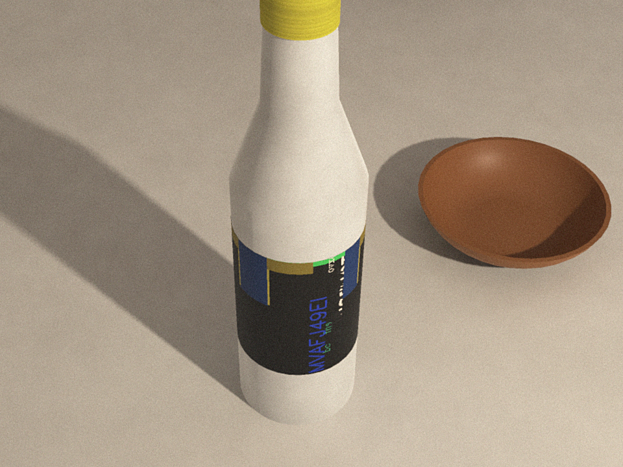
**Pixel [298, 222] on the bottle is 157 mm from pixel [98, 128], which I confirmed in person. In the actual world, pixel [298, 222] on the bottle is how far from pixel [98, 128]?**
157 mm

